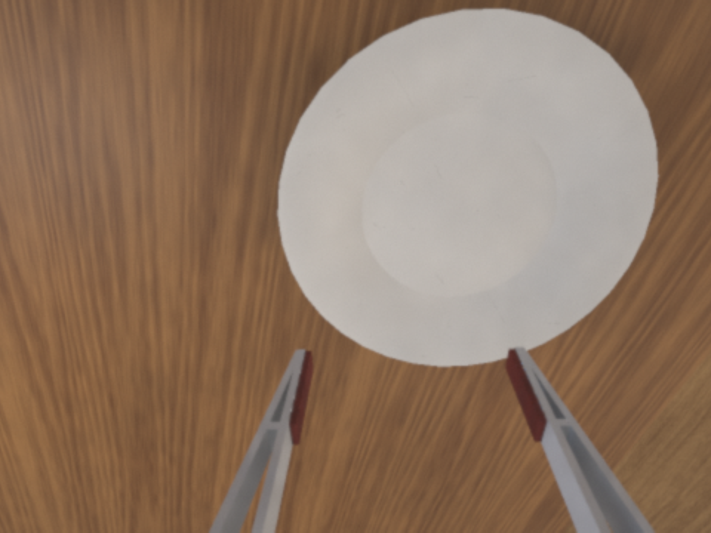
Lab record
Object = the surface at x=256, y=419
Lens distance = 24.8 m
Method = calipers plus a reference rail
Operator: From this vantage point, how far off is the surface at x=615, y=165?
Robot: 15cm
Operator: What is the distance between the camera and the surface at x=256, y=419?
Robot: 24.8 m can't be right. It looks like about 24.8cm.
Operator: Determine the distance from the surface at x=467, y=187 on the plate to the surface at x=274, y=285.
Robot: 10.2cm
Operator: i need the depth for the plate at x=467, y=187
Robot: 16.7cm
